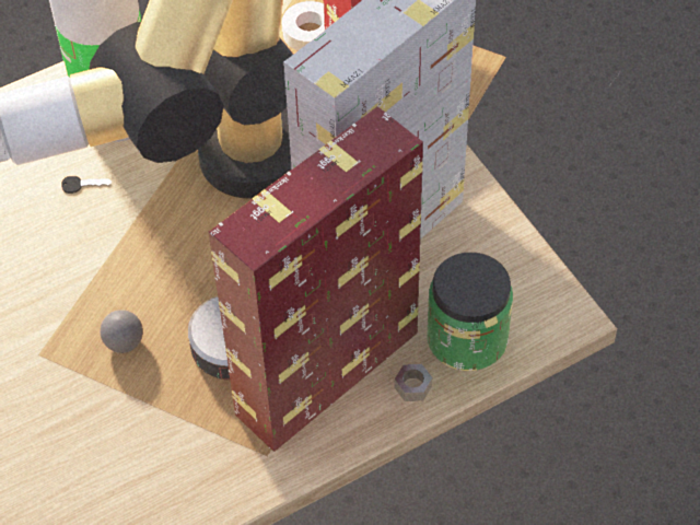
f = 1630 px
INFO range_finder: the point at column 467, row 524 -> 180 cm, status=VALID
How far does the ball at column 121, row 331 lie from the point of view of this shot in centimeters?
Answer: Relative to the camera, the ball at column 121, row 331 sits at a depth of 124 centimetres.
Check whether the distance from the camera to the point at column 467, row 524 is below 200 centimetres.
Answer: yes
